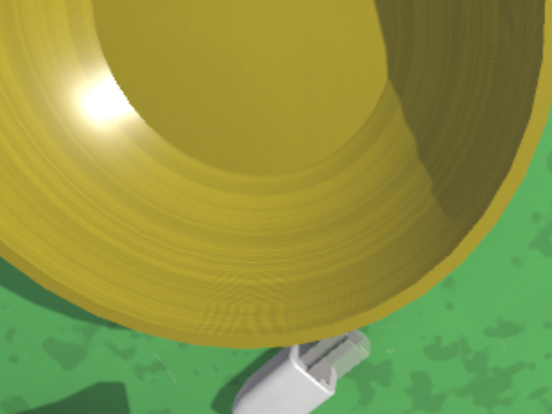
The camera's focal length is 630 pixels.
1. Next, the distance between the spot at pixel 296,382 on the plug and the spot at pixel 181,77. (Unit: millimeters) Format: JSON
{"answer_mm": 78}
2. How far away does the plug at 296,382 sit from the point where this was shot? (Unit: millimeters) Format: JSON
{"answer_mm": 163}
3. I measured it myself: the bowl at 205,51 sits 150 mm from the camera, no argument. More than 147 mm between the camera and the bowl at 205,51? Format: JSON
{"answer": true}
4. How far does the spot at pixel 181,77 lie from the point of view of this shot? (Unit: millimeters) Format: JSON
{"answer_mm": 153}
